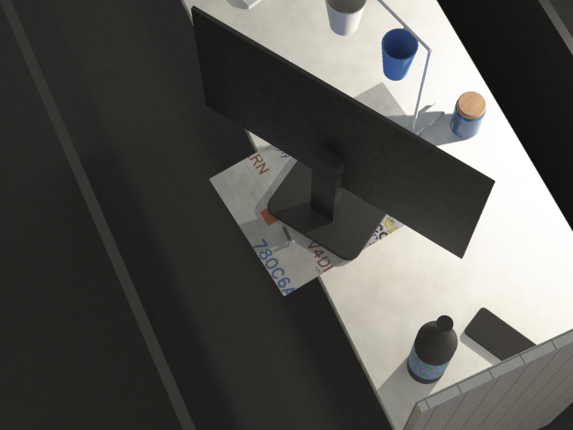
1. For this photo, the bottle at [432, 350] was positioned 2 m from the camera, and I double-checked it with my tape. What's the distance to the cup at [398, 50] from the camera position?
The camera is 2.15 m from the cup at [398, 50].
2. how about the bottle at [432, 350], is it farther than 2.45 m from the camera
no
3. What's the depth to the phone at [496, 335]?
It's 2.21 m away.
